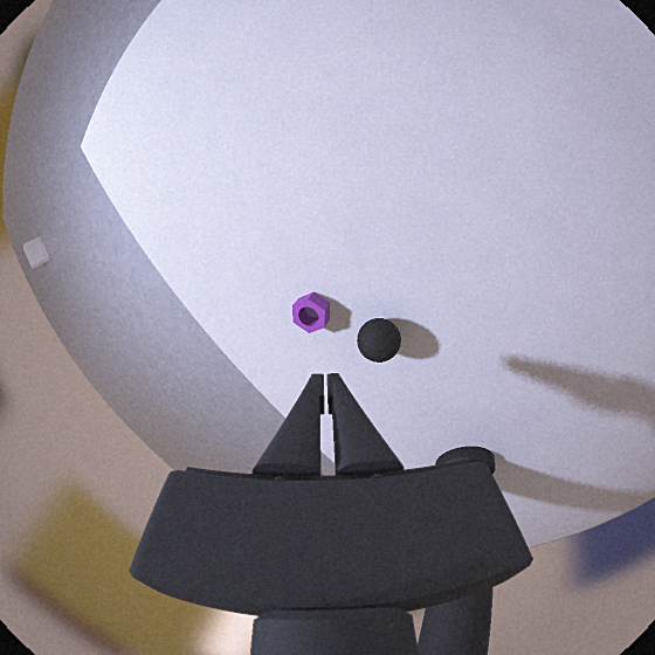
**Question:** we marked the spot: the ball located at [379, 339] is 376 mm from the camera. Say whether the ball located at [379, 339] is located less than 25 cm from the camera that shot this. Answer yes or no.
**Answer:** No.

